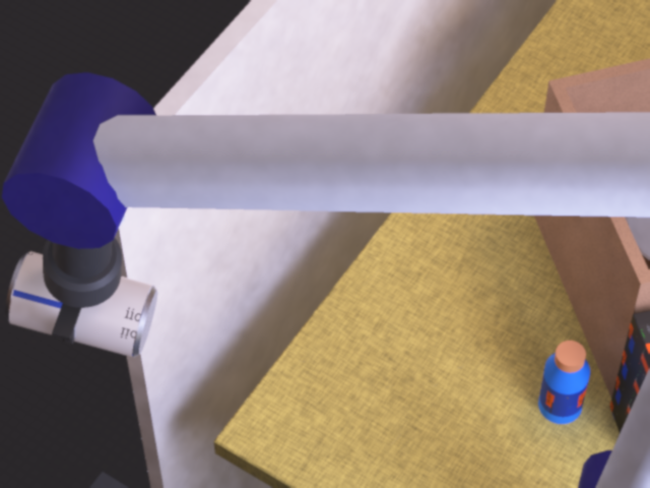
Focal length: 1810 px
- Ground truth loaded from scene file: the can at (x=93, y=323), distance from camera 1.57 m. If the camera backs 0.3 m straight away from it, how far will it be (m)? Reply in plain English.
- It works out to 1.87 m.
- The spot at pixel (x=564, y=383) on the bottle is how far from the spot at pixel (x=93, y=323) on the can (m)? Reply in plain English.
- The spot at pixel (x=93, y=323) on the can and the spot at pixel (x=564, y=383) on the bottle are 0.51 m apart.
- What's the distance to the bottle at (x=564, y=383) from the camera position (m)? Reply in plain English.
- The z-distance from the camera to the bottle at (x=564, y=383) is 1.82 m.
